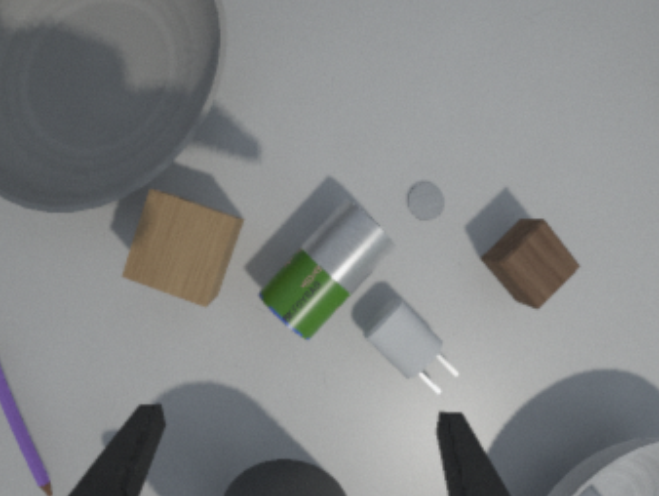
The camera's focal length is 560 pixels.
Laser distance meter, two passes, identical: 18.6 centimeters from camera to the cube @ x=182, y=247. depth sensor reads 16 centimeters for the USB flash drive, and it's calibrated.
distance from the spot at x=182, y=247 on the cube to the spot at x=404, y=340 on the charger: 9 centimeters
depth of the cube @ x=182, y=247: 18.6 centimeters
